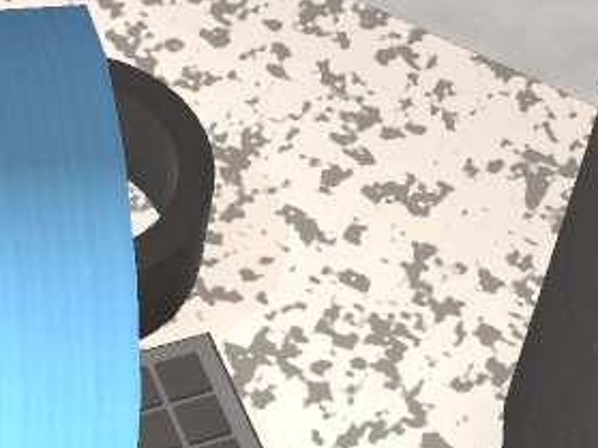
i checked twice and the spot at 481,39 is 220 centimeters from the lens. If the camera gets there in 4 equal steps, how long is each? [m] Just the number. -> 0.55
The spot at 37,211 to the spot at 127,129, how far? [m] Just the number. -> 0.587
